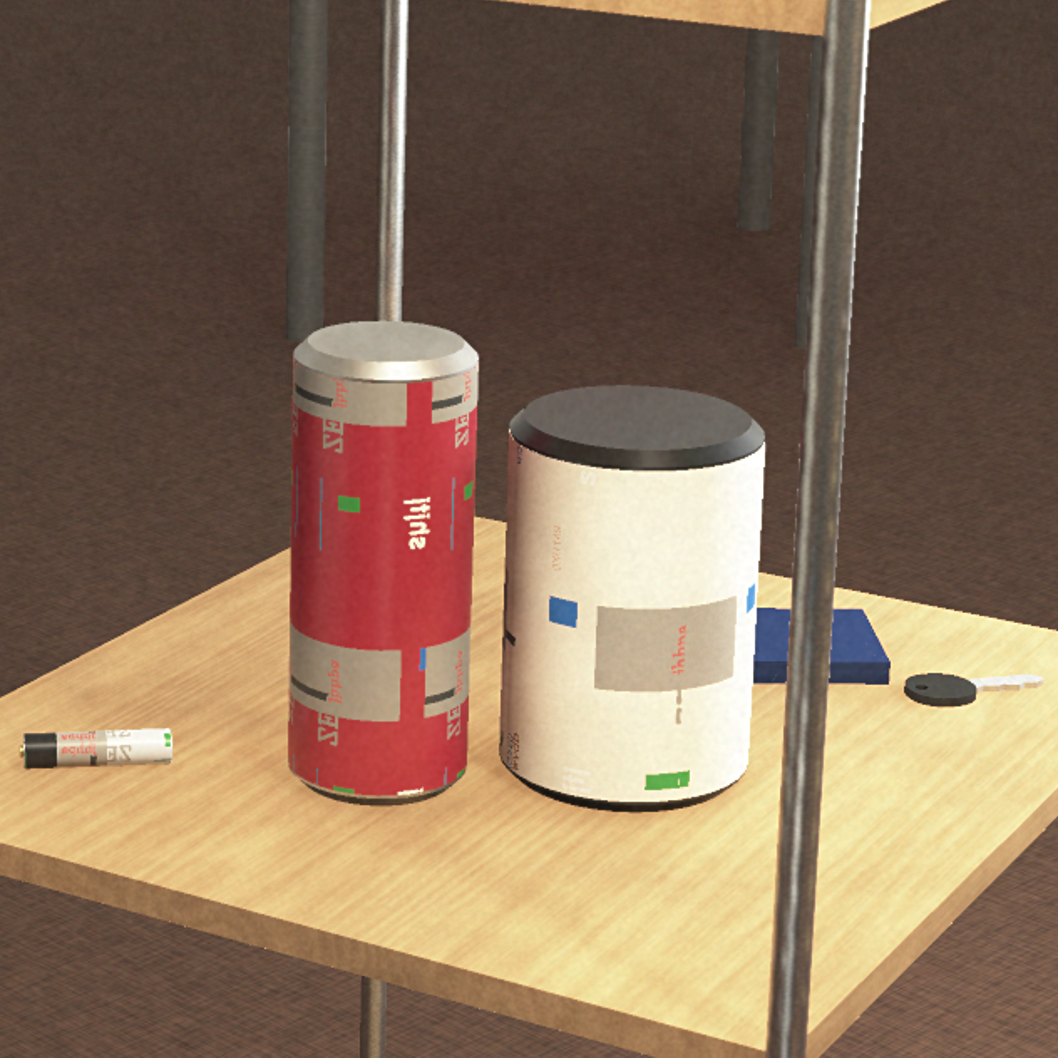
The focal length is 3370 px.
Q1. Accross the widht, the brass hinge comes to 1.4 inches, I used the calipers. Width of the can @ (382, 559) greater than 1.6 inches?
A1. Yes.

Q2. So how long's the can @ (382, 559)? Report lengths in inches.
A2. Maybe 5.5 inches.

